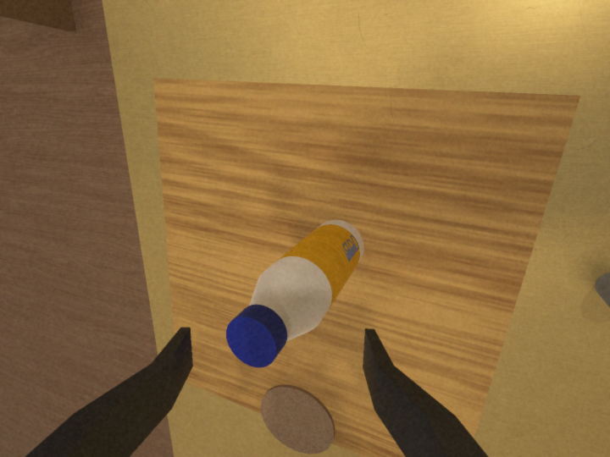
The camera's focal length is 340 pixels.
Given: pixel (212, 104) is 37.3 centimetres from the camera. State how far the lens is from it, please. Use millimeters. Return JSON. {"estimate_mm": 373}
